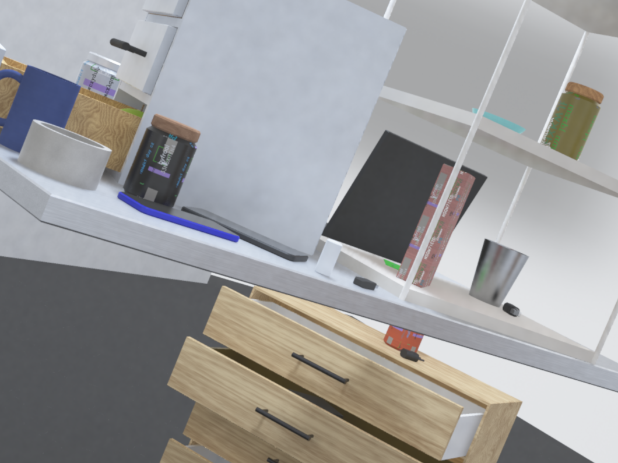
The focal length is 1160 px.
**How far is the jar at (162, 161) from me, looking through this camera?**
137 centimetres

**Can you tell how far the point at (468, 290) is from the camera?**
188 centimetres

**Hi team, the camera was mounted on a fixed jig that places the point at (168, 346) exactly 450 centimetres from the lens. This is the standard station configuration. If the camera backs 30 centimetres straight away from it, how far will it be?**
480 centimetres

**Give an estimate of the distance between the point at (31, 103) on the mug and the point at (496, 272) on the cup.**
70 centimetres

